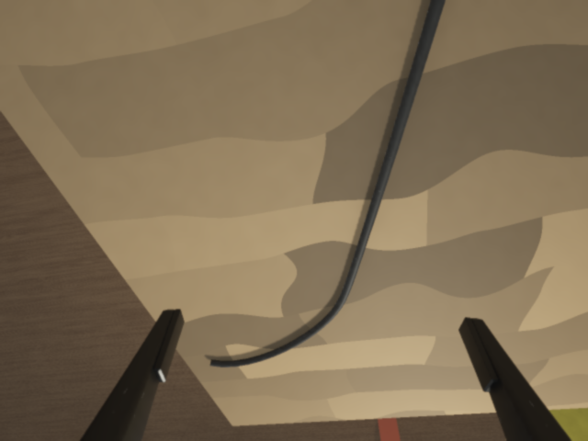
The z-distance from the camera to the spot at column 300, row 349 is 0.327 m.
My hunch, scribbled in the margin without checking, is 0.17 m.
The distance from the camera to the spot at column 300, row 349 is 0.327 m.
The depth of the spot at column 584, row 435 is 1.075 m.
